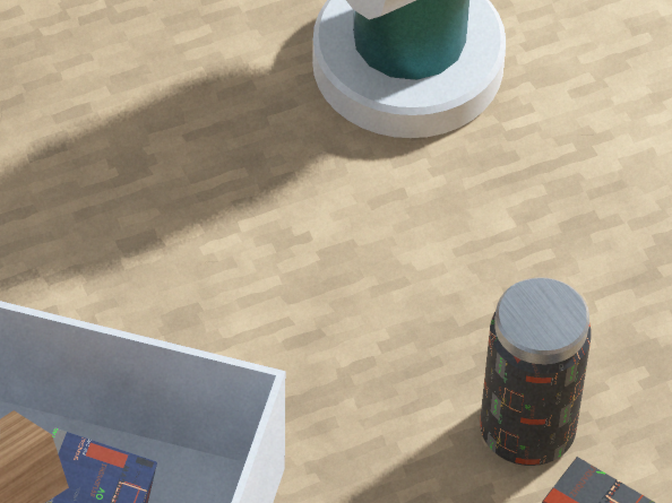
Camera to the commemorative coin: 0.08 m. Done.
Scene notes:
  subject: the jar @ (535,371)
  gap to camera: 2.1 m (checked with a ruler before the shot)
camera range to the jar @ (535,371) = 2.1 m.
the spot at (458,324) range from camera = 2.28 m.
